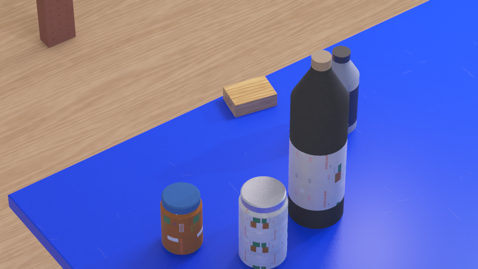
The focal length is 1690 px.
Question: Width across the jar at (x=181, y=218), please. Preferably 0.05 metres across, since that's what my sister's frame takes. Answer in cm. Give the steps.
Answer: Distance ≈ 255.3 cm
Endpoints: (161, 219), (202, 217)
Size in pixels = √((202 − 161)² + (219 − 217)²) = 41 px
Actual size = distance × size in pixels / focal length = 255.3 × 41 / 1690 = 6.2 cm
